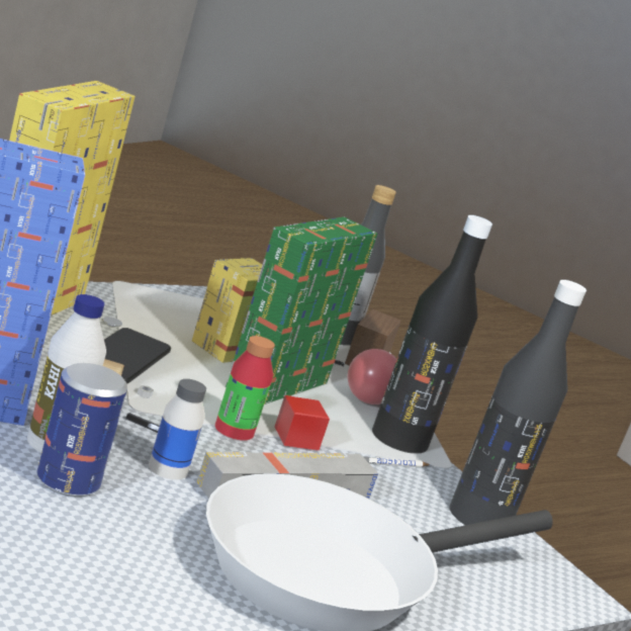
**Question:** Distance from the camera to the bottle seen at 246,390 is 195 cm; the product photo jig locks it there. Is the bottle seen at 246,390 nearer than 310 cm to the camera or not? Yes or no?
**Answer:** Yes.

